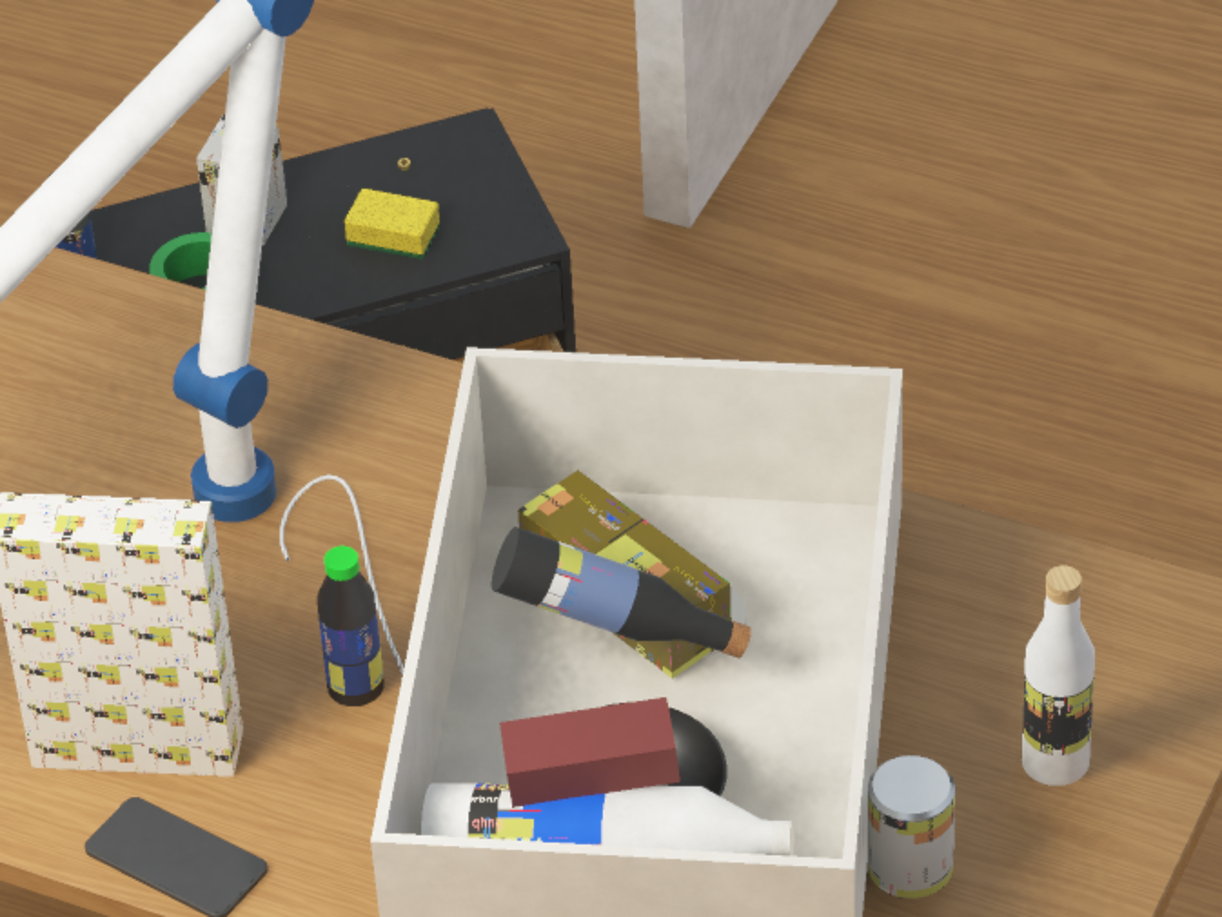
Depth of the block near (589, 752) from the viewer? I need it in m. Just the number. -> 3.91
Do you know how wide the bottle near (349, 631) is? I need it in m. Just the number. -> 0.05
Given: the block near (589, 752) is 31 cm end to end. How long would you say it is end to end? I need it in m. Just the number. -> 0.31
